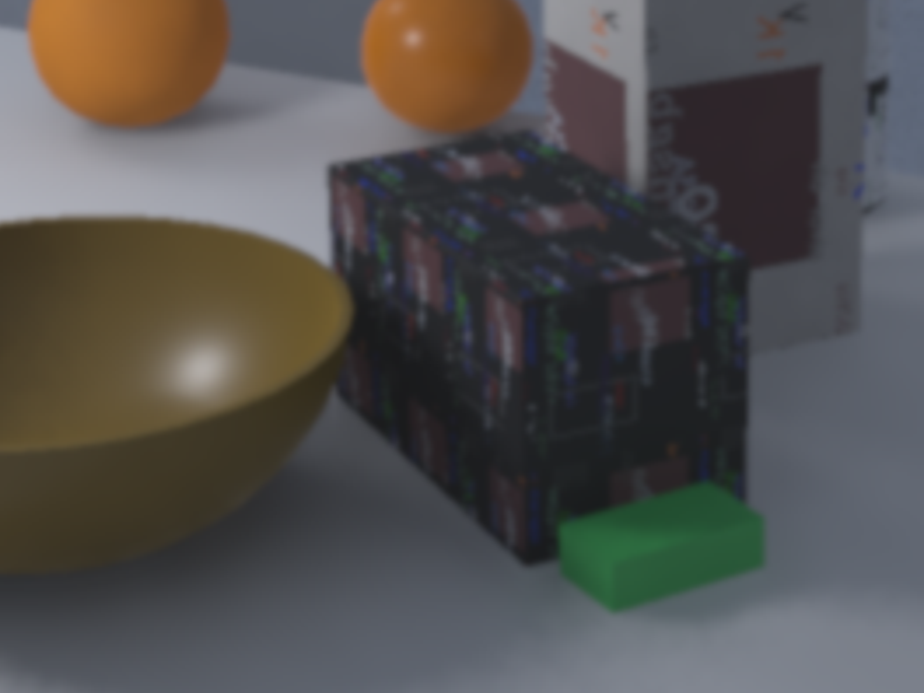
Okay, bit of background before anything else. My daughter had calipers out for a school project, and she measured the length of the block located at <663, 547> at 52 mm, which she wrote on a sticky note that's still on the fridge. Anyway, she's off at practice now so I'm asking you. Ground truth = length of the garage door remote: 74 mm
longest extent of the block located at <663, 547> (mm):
52
